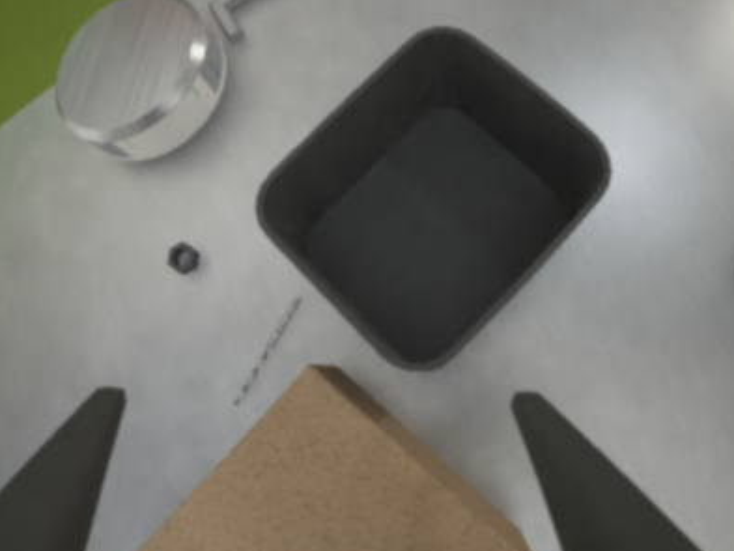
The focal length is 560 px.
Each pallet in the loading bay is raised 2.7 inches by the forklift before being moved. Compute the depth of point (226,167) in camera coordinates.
10 inches.

